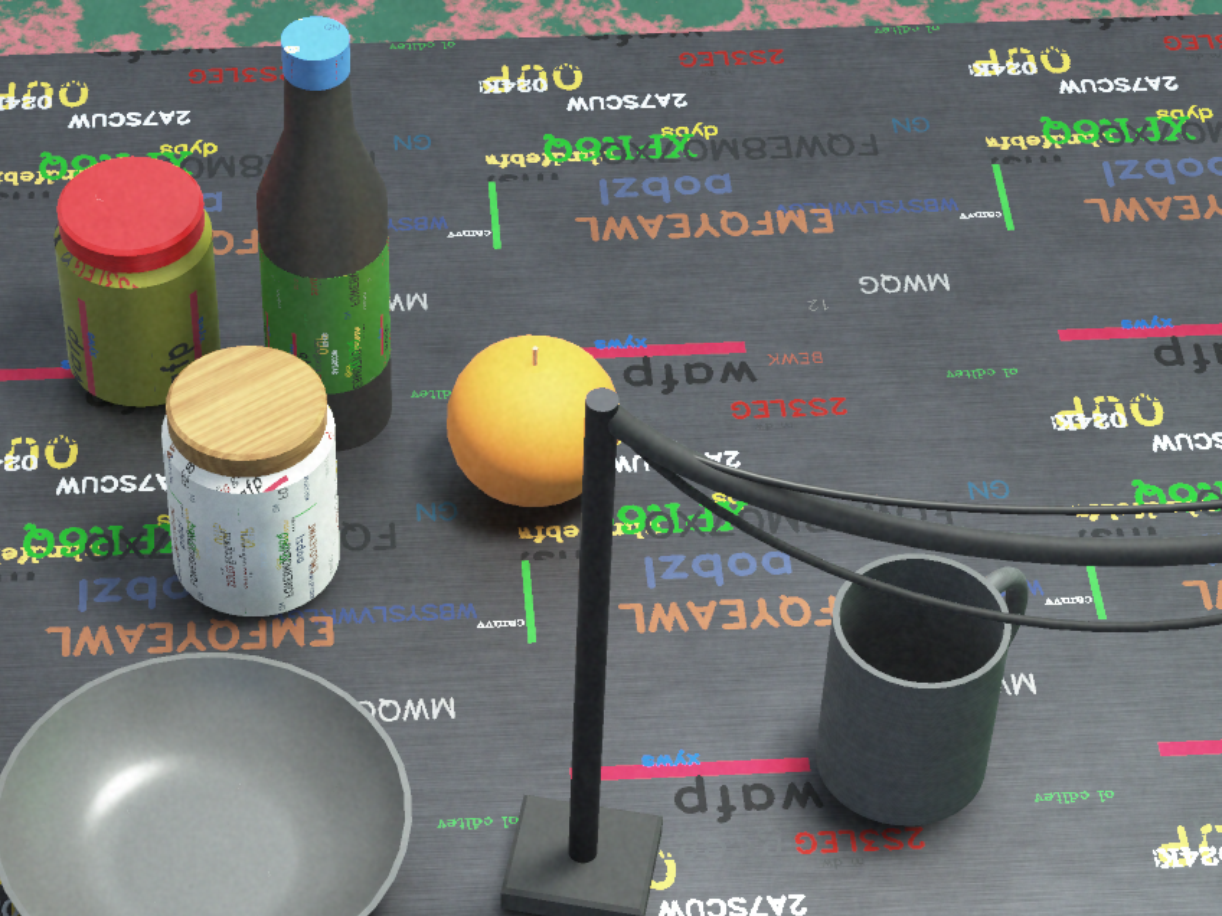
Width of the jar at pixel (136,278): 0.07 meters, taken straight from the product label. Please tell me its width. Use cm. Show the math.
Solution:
Real span ≈ 7.0 cm (from the question)
So the width is 7.0 cm.
